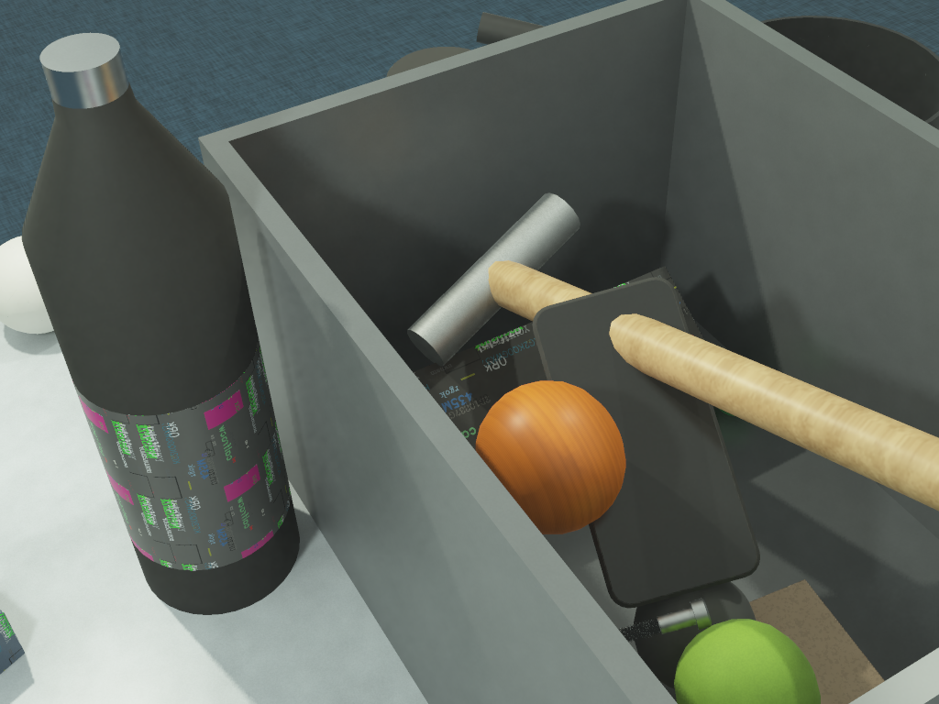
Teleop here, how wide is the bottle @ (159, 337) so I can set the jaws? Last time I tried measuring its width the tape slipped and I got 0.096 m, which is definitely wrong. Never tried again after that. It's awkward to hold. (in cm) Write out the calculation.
Depth ~ 52.6 cm
Edges: (64, 355), (248, 288)
Size in the image = sqrt((248 - 64)**2 + (355 - 288)**2) = 196 px
Focal length ~ 1180 px
Real size = depth * size in the image / focal length = 52.6 * 196 / 1180 = 8.7 cm
